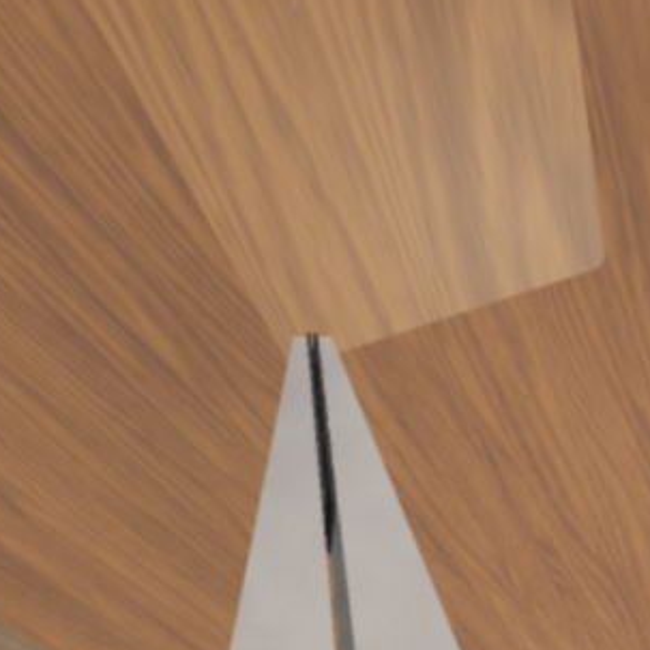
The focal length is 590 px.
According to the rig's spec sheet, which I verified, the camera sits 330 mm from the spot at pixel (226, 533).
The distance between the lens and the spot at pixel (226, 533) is 330 mm.
